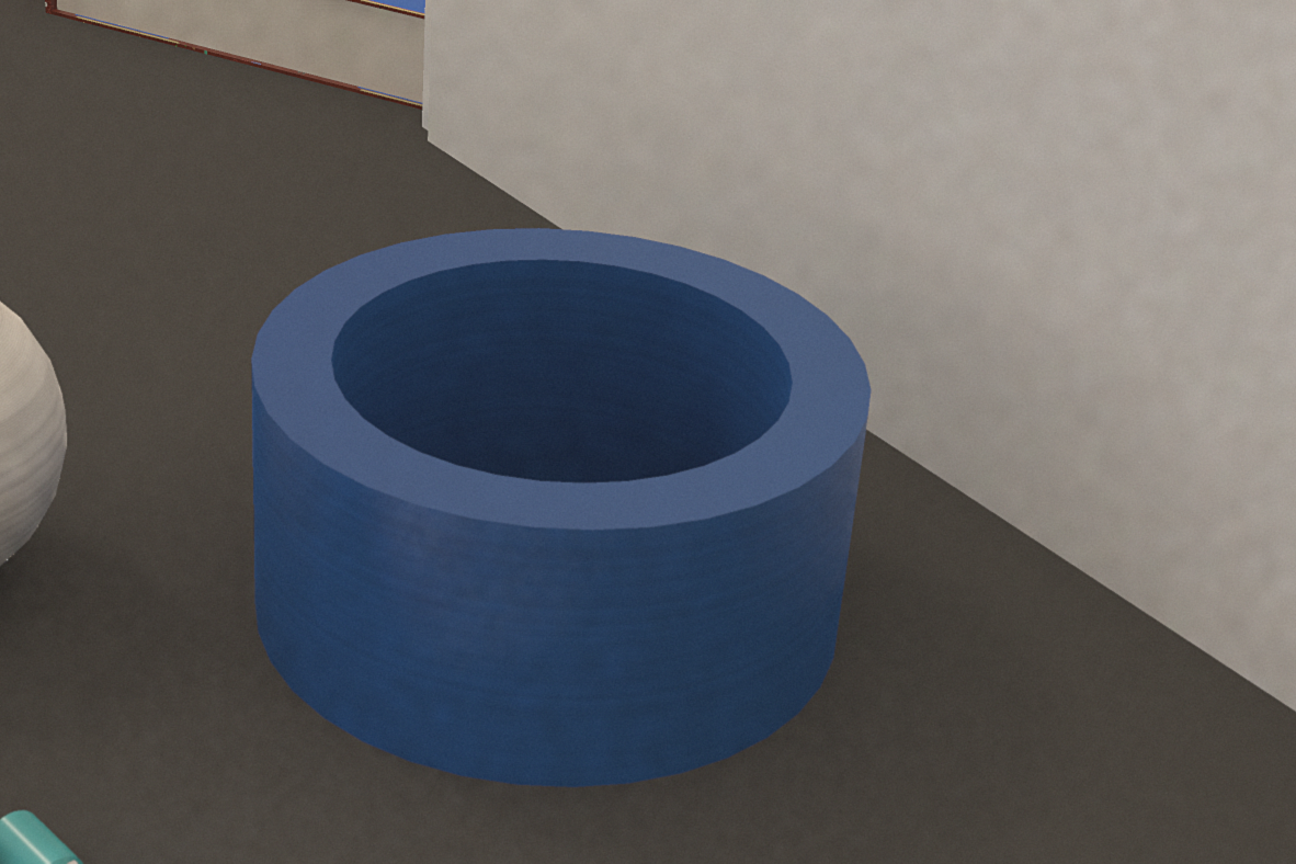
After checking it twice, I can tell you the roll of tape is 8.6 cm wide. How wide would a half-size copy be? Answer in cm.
4.3
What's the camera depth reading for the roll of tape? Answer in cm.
30.1
